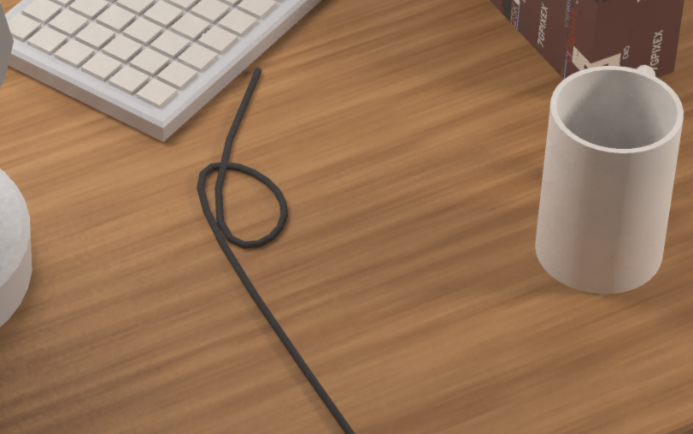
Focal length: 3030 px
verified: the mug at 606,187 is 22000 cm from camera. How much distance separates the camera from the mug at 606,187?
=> Roughly 152 cm. The 22000 cm figure must have the wrong number or unit.
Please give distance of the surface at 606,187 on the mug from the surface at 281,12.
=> roughly 27 cm
